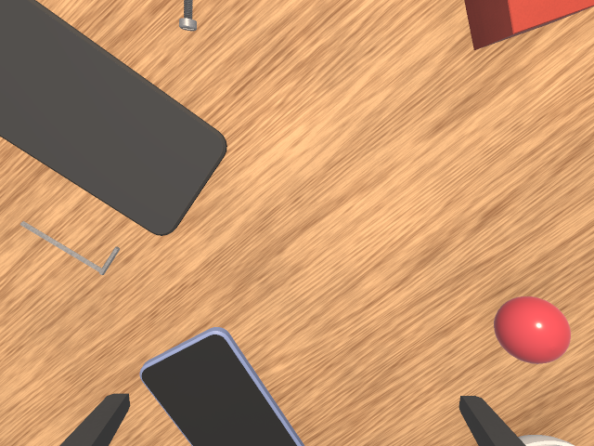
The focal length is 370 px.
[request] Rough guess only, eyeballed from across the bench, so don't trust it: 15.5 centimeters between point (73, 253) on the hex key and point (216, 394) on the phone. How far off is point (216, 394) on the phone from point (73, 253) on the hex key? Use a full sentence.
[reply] From point (73, 253) on the hex key to point (216, 394) on the phone it is 13.9 centimeters.
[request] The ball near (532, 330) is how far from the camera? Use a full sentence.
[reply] The camera is separated from the ball near (532, 330) by 22.4 centimeters.
